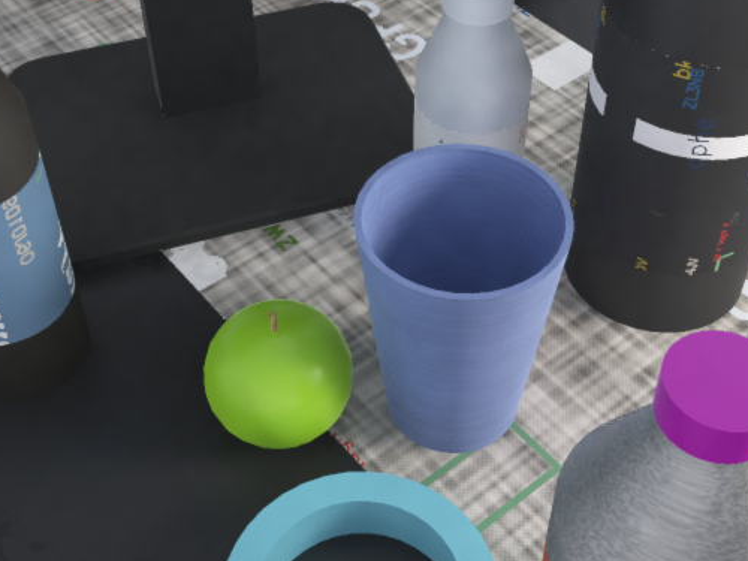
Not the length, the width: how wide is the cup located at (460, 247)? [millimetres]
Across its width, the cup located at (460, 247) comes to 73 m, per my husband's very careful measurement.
Roughly 73 millimetres. The 73 m figure must have the wrong number or unit.
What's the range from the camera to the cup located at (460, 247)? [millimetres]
about 497 millimetres
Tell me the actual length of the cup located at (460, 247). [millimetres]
about 125 millimetres
